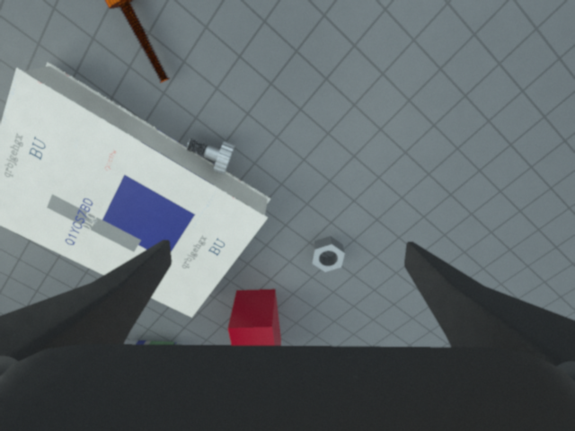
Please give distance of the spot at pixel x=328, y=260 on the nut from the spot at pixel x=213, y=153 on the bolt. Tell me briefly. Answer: Close to 5.4 in.
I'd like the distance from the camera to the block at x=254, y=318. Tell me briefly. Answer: Approximately 12.3 in.
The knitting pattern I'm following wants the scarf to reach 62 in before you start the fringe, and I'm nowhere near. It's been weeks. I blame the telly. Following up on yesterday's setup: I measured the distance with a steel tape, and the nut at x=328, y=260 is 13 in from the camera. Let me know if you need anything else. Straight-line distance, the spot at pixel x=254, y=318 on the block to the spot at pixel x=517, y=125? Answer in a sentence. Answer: I get 10.4 in.
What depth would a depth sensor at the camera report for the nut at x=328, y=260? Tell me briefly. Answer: Depth: 13 in.
